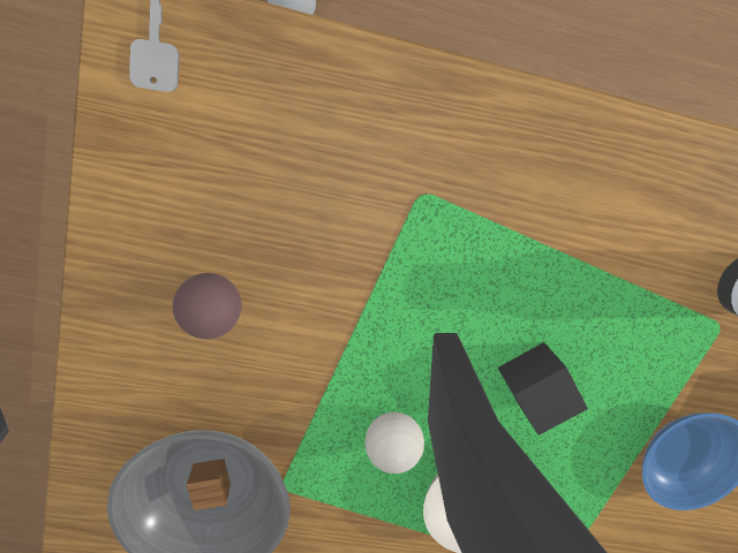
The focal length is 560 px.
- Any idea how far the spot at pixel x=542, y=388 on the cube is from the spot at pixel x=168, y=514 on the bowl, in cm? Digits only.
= 29
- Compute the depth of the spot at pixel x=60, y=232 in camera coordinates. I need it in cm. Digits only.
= 120.1
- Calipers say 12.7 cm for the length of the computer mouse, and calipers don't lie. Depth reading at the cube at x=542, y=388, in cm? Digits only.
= 37.9
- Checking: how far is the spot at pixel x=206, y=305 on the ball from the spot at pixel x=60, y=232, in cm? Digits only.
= 103.8
